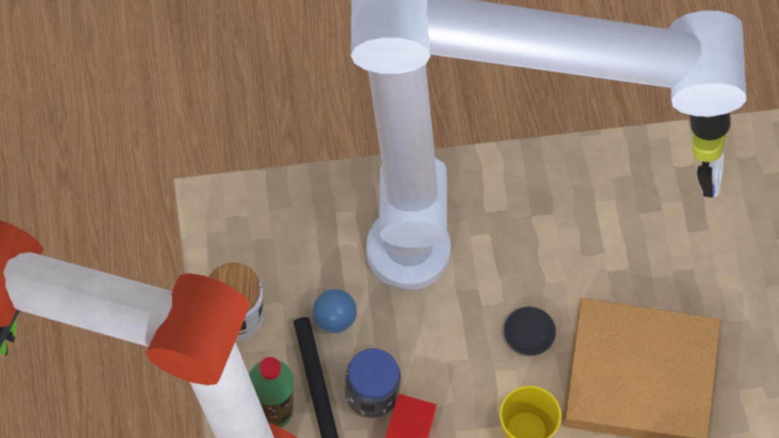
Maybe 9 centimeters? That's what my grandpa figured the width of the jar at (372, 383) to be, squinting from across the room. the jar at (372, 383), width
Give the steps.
Depth ≈ 349.8 cm
Edges: (345, 383), (400, 383)
Size in the image = 400 − 345 = 55 px
Focal length ≈ 2410 px
Real size = depth × size in the image ÷ focal length = 349.8 × 55 ÷ 2410 = 8.0 cm
